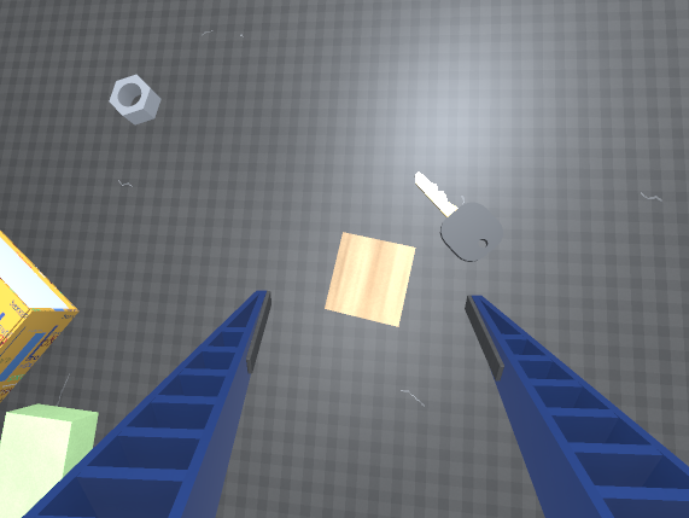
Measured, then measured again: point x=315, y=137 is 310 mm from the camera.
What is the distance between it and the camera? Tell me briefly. In camera coordinates, point x=315, y=137 has a depth of 310 mm.
